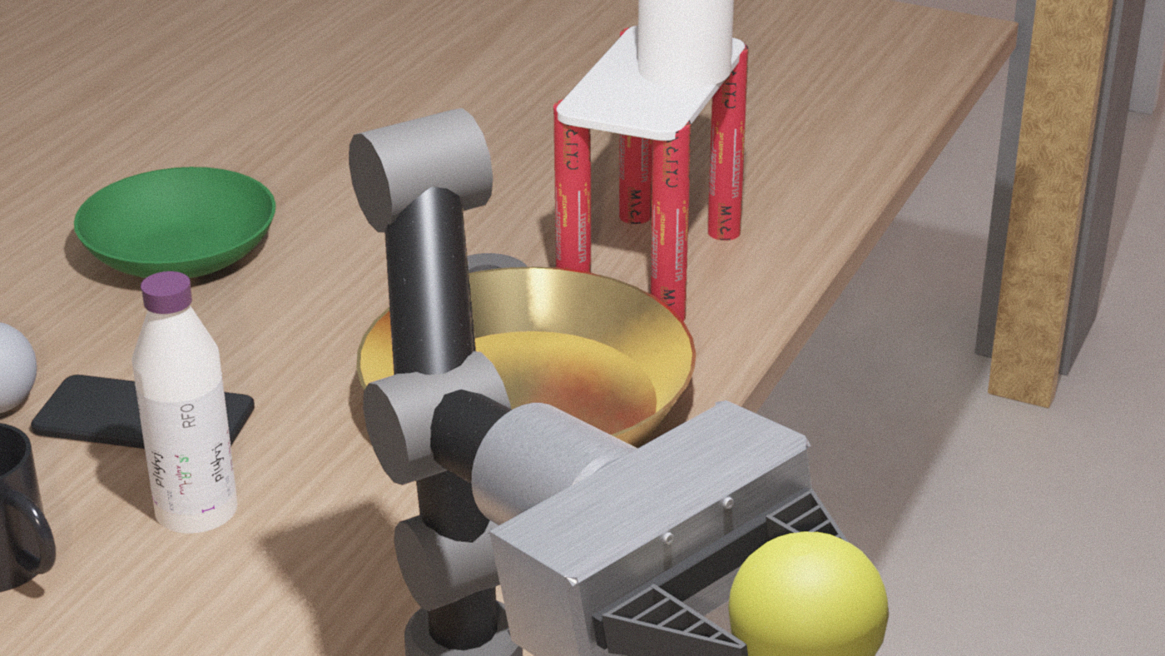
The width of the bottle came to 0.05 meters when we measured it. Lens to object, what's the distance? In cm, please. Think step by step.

Physical span = 5.0 cm (your figure)
Endpoints: (139, 408), (224, 396)
Span in the image = √((224 − 139)² + (408 − 396)²) = 86 px
Focal length ≈ 1980 px
Depth = focal length × physical span / span in the image = 1980 × 5.0 / 86 = 115.1 cm
